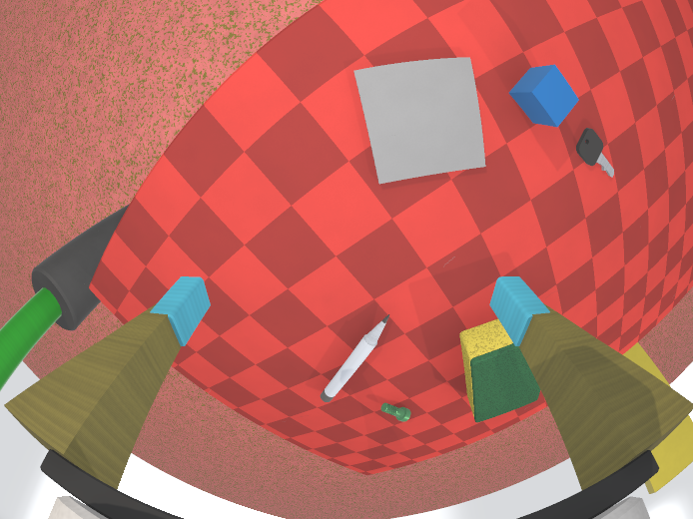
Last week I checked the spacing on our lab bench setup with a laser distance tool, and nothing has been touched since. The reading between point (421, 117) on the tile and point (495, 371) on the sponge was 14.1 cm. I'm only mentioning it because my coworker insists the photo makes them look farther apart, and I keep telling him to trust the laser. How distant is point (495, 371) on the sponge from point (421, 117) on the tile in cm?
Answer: You said it's 14.1 centimetres.
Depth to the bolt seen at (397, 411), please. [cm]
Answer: It's 19.2 centimetres away.
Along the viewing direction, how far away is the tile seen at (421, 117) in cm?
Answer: The depth is 10.1 centimetres.
